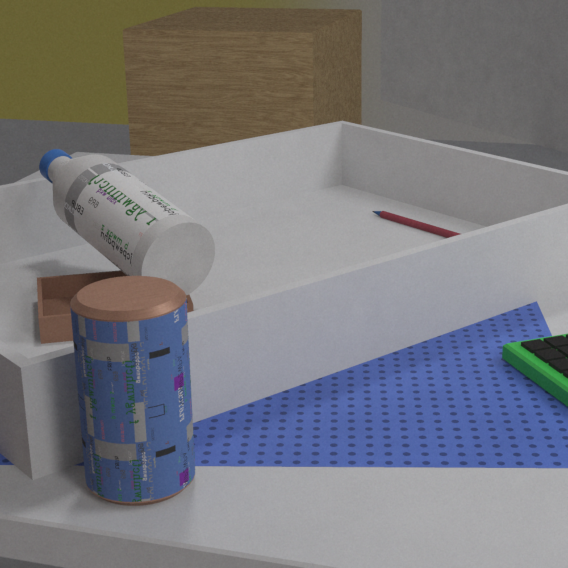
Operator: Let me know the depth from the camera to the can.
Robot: The can sits about 64.8 cm away.
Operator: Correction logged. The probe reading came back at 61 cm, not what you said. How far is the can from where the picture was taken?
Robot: From what you told me, 61 cm.
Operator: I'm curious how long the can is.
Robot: 12.6 cm.
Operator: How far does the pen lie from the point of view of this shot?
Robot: The camera is 109.9 cm from the pen.
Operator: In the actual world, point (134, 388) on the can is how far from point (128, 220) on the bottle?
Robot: I get 27.9 cm.
